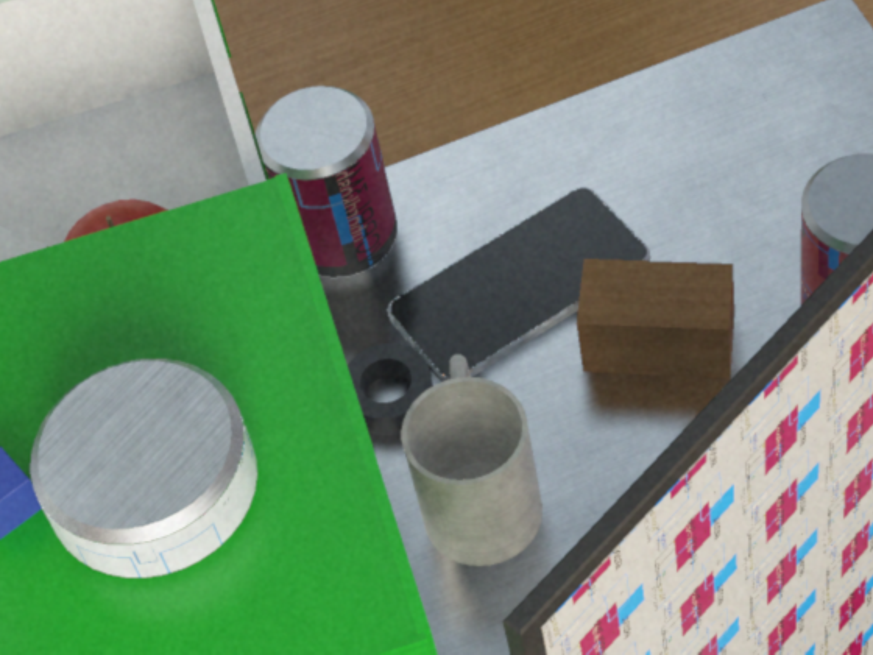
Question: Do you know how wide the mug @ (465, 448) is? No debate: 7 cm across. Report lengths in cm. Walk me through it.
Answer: Physical size = 7.0 cm (from the question)
There's nothing to calculate: the width is 7.0 cm.
